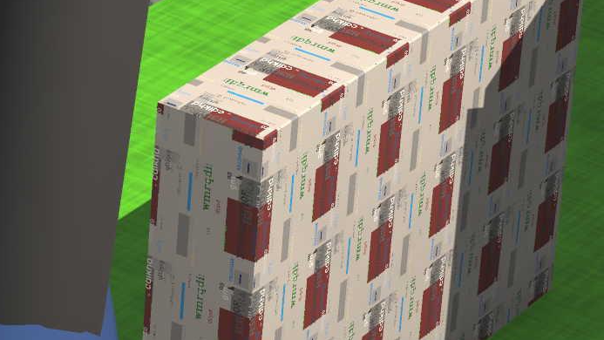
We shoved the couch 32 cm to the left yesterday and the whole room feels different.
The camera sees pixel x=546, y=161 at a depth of 209 cm.
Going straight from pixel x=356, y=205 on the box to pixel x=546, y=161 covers 18 cm.
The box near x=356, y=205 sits 193 cm from the camera.
